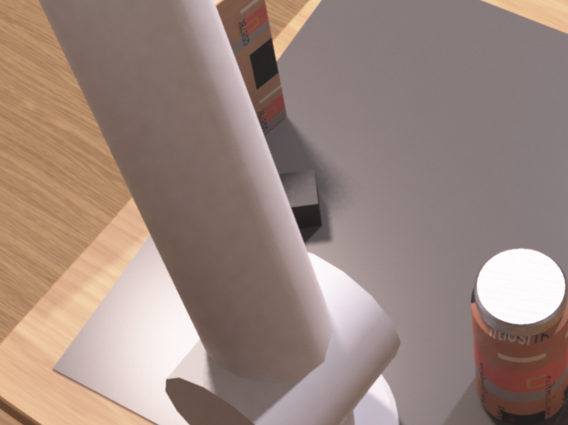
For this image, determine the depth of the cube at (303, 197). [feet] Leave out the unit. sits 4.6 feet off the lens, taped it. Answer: 4.6
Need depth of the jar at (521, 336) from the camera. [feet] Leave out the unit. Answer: 4
